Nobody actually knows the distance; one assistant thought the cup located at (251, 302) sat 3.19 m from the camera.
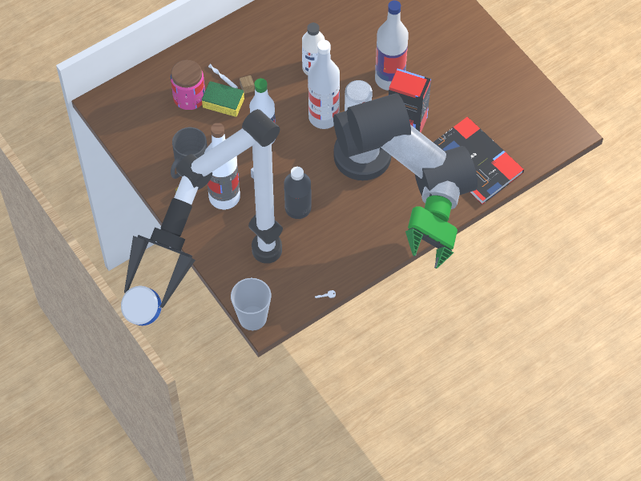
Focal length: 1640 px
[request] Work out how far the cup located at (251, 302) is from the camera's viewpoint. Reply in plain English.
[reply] That's 3.83 m.
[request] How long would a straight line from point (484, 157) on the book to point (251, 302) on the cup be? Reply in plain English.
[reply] 0.69 m or so.
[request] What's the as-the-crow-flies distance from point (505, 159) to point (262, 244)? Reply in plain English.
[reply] 0.65 m or so.
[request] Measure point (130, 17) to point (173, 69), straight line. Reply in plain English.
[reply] Somewhere around 1.39 m.
